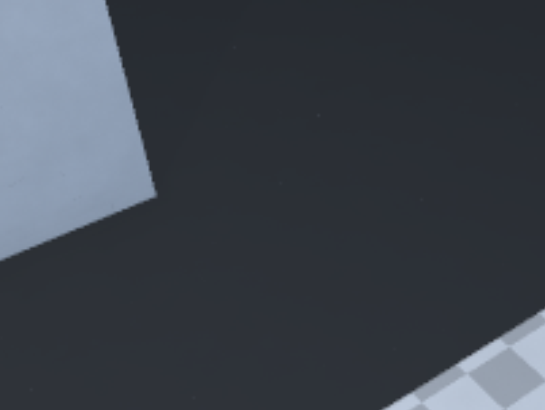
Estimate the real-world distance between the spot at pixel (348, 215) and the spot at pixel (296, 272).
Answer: 0.15 meters
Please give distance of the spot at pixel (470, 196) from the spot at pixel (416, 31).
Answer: 0.57 meters
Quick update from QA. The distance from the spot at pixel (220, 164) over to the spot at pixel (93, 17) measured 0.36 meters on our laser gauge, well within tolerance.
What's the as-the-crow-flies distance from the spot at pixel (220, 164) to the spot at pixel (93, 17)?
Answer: 0.36 meters
